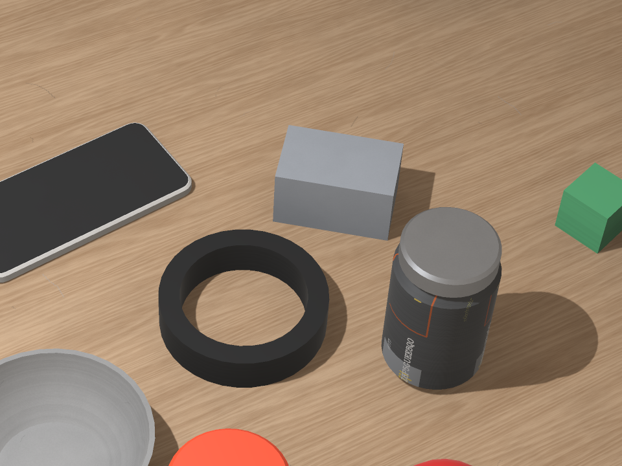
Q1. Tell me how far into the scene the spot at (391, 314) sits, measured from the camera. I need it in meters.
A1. 0.893

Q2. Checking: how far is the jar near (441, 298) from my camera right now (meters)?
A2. 0.855

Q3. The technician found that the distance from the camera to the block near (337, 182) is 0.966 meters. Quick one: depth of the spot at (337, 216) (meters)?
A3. 0.984

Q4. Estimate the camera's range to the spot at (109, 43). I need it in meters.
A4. 1.098

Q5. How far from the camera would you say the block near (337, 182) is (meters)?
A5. 0.966

